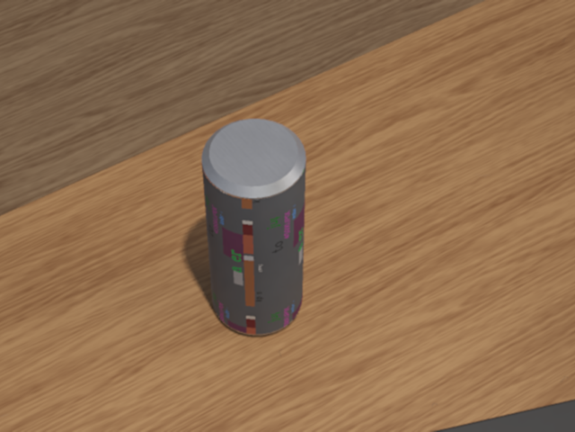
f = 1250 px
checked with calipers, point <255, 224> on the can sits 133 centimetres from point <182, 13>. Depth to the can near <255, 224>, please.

63 centimetres

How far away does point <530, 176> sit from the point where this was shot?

80 centimetres

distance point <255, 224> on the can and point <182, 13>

133 centimetres

